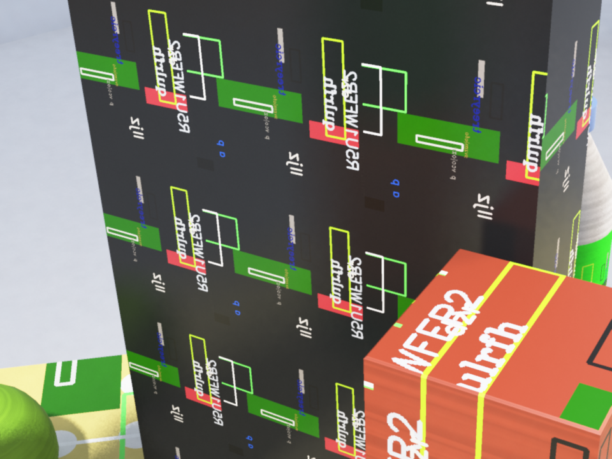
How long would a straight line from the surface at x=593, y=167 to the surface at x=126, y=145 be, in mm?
242
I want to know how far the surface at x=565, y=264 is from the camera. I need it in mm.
402
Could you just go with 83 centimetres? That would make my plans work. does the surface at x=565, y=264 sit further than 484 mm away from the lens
no
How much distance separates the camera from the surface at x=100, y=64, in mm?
424
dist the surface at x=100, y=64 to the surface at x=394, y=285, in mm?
149
